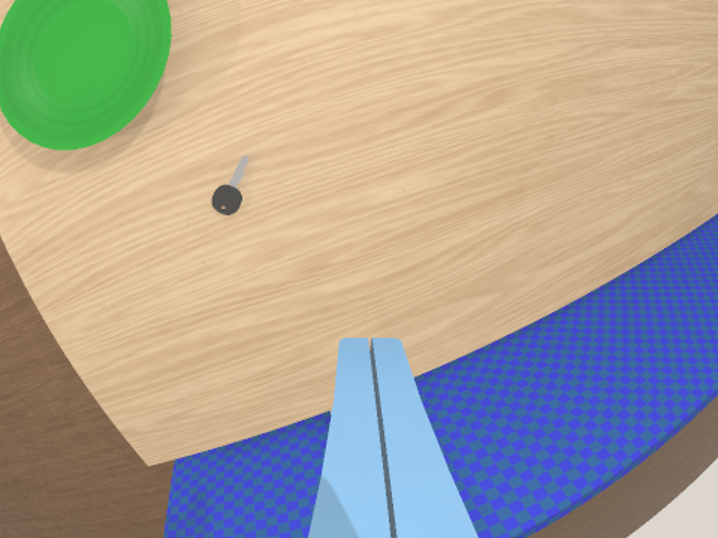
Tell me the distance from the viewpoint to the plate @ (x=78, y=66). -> 25.9 cm
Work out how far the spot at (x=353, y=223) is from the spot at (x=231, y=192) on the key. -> 11.6 cm
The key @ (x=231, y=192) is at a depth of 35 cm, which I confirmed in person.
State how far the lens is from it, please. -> 35 cm
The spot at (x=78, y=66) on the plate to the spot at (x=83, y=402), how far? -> 125 cm
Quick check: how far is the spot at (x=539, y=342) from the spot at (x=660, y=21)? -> 52.5 cm
